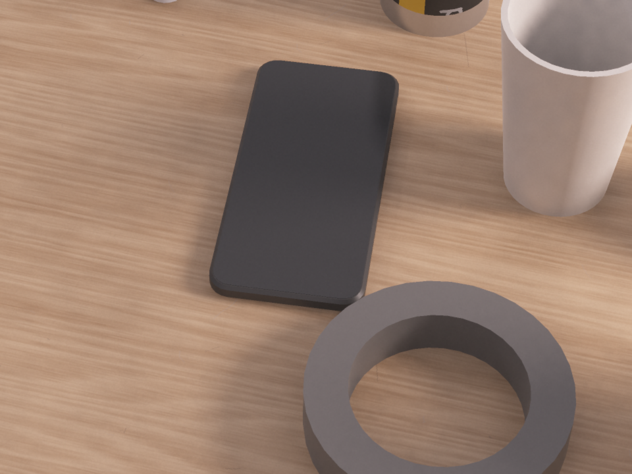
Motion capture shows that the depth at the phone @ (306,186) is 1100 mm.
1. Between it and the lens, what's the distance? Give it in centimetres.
110 cm
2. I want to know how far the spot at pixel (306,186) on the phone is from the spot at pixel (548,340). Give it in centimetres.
19.6 cm
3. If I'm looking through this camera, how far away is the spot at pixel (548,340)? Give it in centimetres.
99.9 cm
